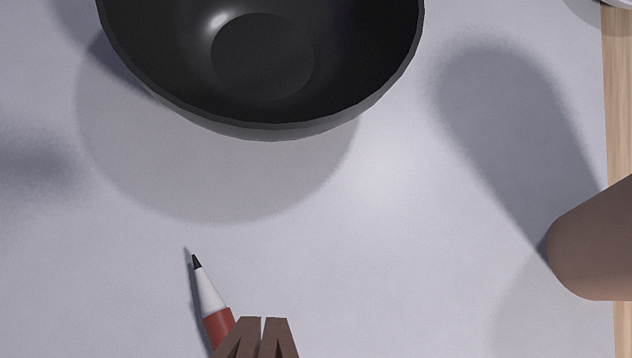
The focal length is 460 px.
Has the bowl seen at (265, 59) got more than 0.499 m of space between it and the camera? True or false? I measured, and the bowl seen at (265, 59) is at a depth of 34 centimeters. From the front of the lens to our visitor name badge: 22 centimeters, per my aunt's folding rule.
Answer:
False.
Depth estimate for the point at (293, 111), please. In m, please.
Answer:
0.325 m.
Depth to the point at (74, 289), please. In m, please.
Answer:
0.273 m.
